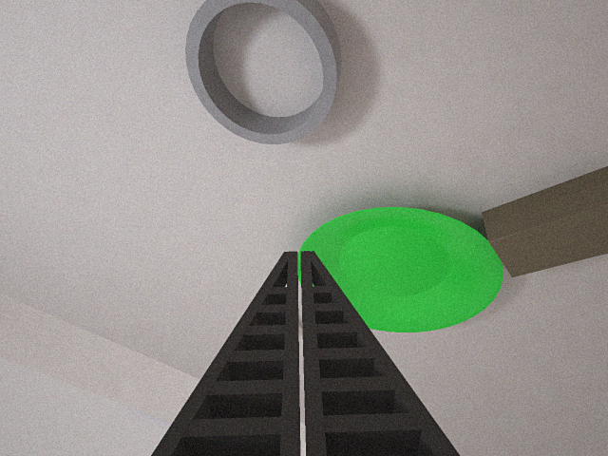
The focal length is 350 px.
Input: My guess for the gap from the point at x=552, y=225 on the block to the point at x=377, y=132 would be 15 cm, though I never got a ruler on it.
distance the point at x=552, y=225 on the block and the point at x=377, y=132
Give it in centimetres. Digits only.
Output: 13.1
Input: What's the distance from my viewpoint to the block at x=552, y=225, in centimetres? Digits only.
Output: 23.1
